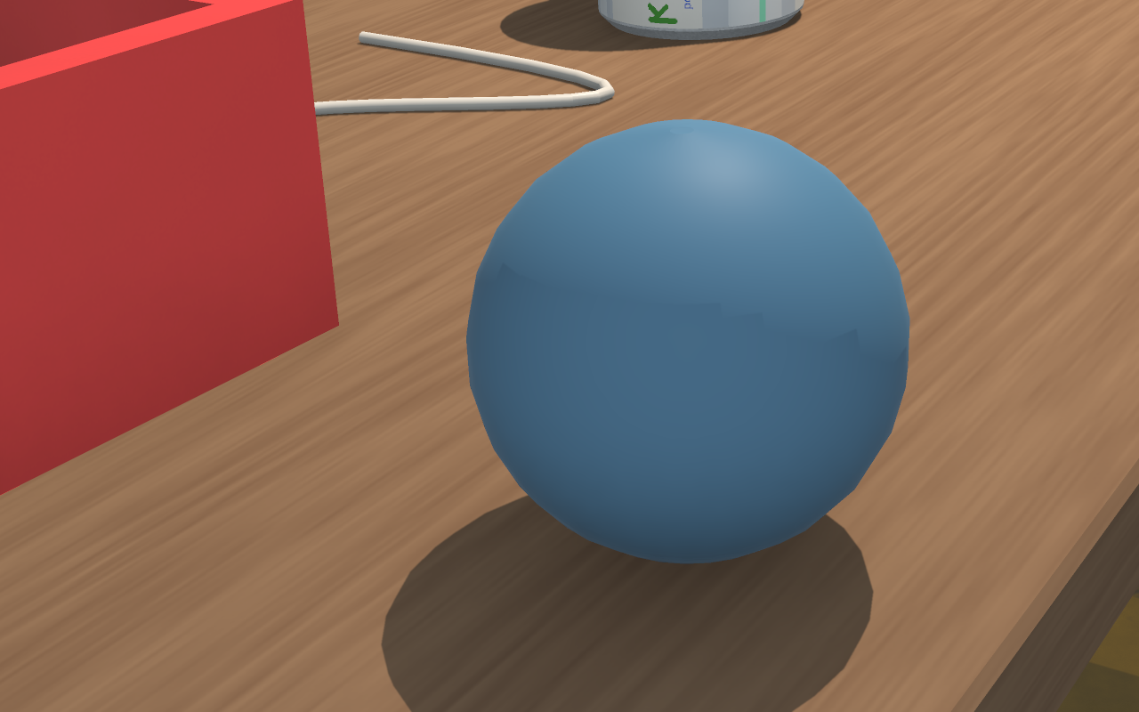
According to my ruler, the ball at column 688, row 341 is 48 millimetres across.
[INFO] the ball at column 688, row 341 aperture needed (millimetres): 48
